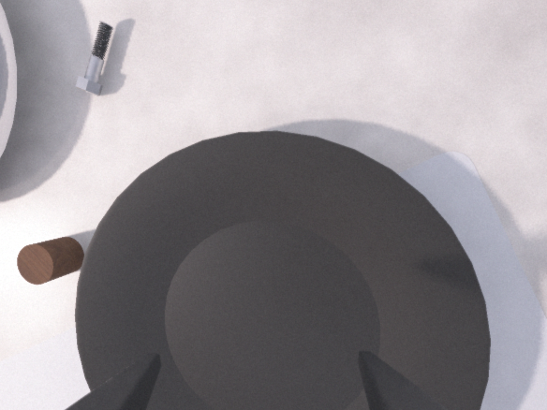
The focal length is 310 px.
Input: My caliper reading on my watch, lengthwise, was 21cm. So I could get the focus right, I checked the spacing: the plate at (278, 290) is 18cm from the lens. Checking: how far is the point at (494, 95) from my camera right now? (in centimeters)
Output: 15.8cm
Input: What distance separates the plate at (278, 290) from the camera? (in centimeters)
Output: 18cm
